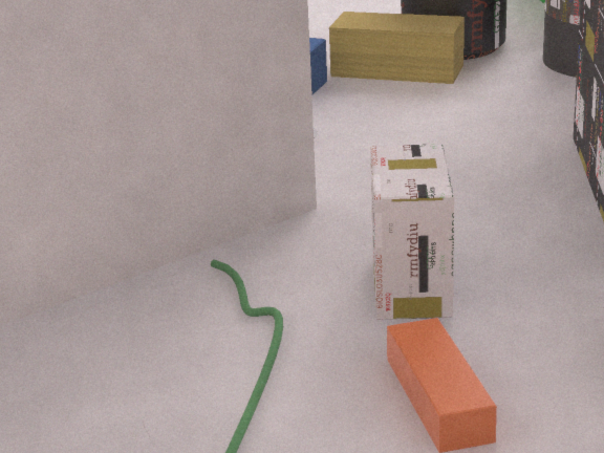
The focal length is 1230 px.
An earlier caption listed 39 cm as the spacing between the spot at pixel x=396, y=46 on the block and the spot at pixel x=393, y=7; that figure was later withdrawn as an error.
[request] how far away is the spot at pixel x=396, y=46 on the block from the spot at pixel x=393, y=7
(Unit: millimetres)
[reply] 189 mm
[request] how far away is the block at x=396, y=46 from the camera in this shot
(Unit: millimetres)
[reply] 901 mm
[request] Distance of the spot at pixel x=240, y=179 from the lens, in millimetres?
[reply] 681 mm
